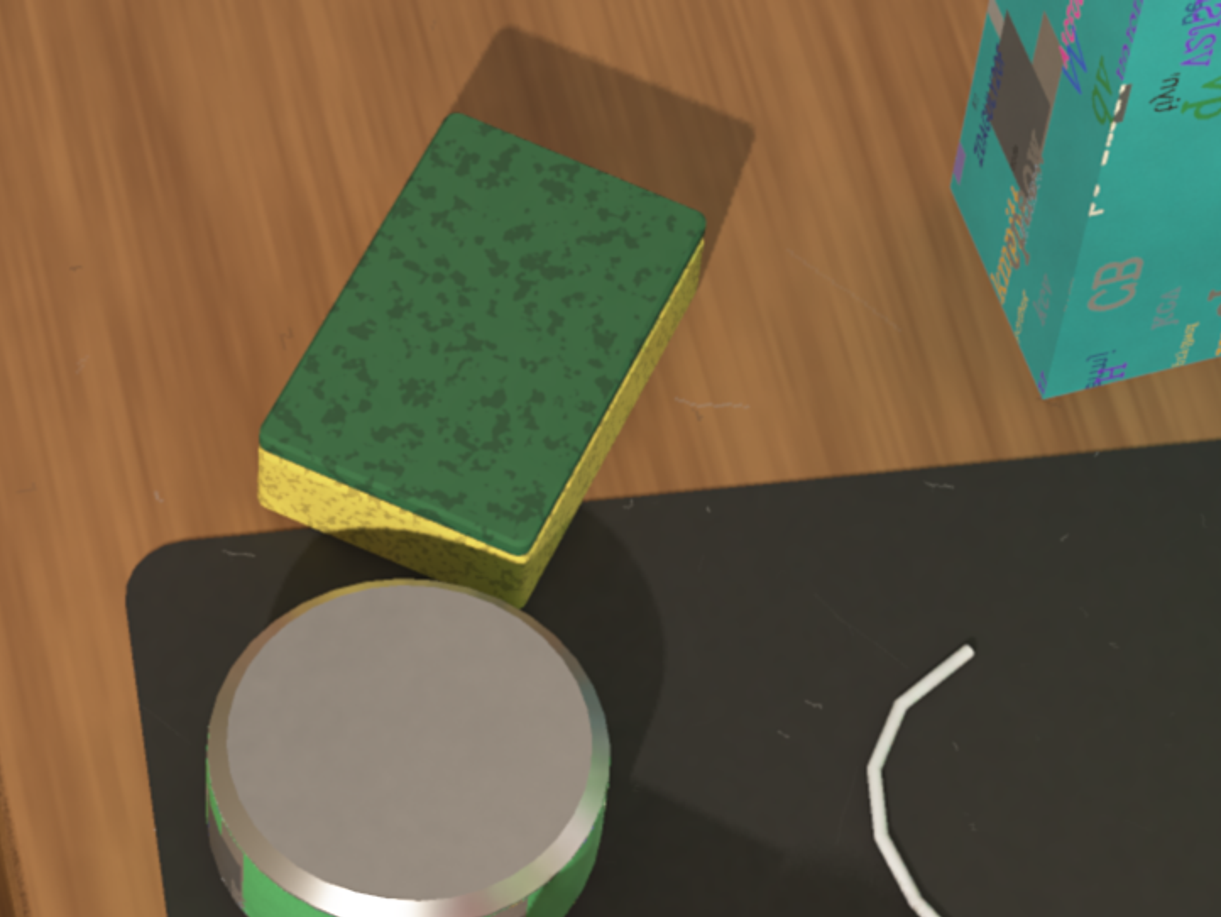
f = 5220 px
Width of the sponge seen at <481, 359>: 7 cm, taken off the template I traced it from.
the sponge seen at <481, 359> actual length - 11 cm
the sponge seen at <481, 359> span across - 7 cm
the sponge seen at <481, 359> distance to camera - 118 cm
